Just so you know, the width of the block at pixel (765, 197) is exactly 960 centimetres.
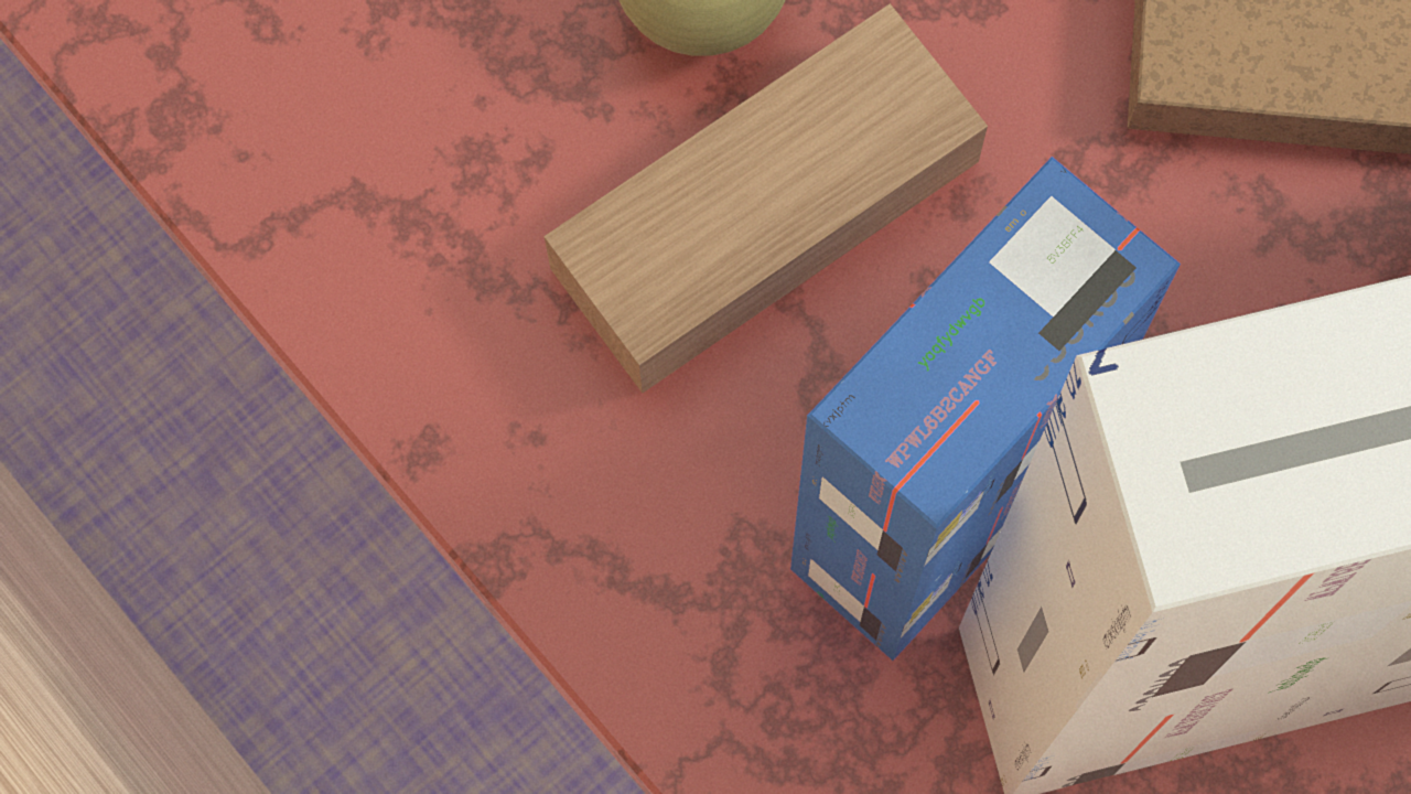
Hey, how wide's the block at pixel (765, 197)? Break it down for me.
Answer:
960 centimetres can't be right, so I'll go by the picture.
Depth ≈ 83.2 cm
Edges: (716, 120), (819, 270)
Size in pixels = √((819 - 716)² + (270 - 120)²) = 182 px
Focal length ≈ 2710 px
Physical size = depth × size in pixels / focal length = 83.2 × 182 / 2710 = 5.6 cm
